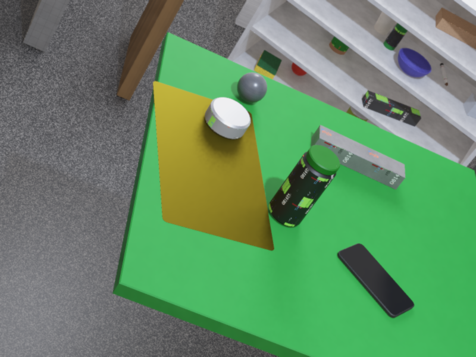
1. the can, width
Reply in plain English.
My estimate is 0.08 metres.
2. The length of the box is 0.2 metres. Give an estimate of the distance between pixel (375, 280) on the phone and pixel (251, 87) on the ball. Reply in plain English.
I get 0.45 metres.
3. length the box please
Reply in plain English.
I'll go with the given 0.2 metres.
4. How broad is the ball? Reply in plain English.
0.06 metres
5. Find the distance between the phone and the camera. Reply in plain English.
1.9 metres from the camera.
